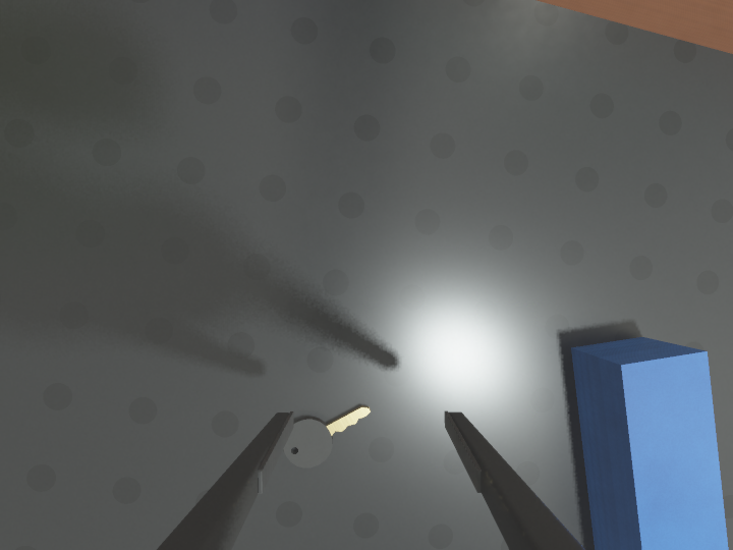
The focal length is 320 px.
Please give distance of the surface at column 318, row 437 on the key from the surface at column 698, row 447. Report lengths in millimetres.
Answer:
193 mm
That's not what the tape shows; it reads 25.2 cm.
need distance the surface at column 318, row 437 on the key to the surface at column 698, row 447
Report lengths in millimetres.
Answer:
252 mm
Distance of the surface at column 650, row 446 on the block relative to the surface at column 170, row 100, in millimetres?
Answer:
397 mm
